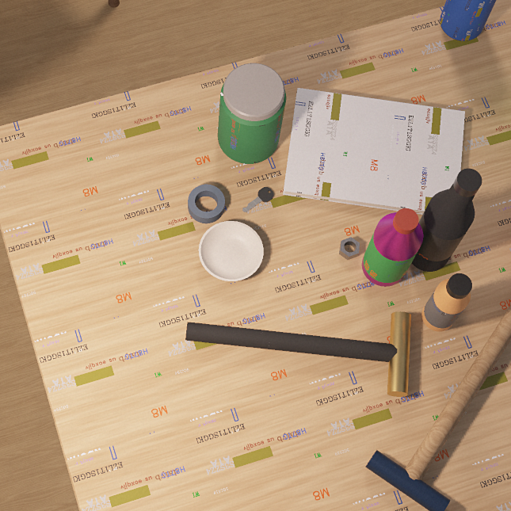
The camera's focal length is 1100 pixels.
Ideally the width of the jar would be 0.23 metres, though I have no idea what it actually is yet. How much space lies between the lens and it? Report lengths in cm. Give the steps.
True size ≈ 8.4 cm
Edge pixels: (219, 111), (283, 115)
Apparent size = √((283 − 219)² + (115 − 111)²) = 64 px
Depth = focal length × true size ÷ apparent size = 1100 × 8.4 ÷ 64 = 144.4 cm
